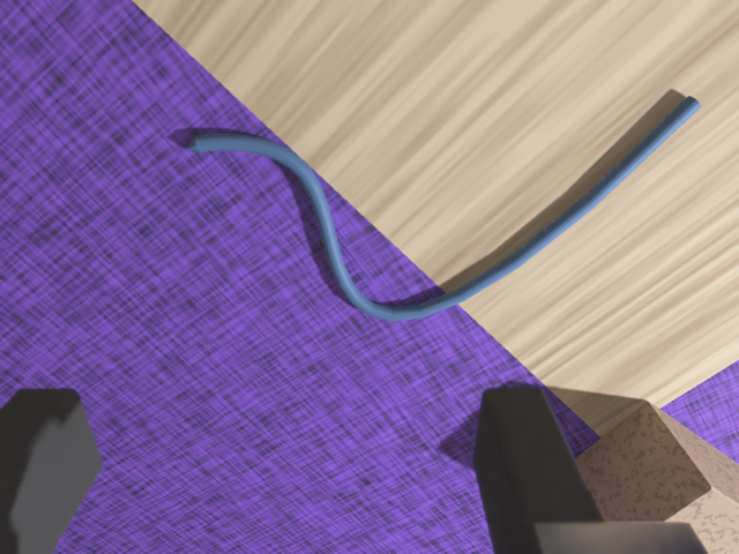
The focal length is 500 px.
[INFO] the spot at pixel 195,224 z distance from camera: 8 inches
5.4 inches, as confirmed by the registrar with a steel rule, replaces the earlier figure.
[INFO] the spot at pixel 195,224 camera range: 5.4 inches
